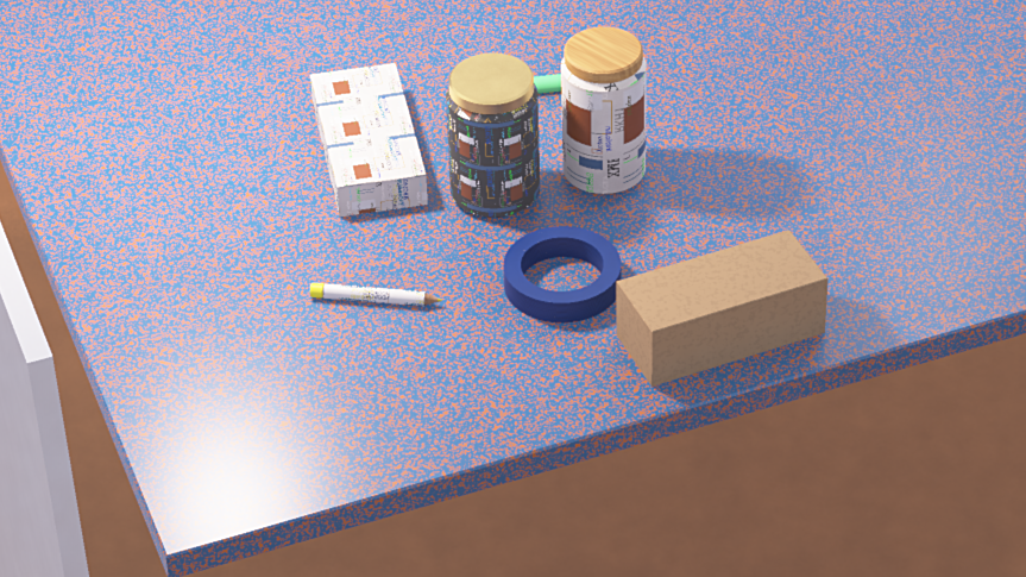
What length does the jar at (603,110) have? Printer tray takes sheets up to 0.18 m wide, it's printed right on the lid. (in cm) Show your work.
Depth ≈ 275.8 cm
Edges: (603, 27), (603, 194)
Apparent size = 194 − 27 = 167 px
Focal length ≈ 2930 px
Actual size = depth × apparent size / focal length = 275.8 × 167 / 2930 = 15.7 cm
